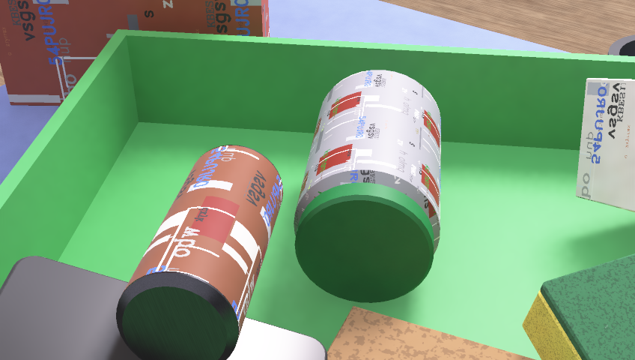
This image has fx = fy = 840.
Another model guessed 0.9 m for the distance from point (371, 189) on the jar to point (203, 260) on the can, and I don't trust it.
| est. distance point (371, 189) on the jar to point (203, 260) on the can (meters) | 0.113 |
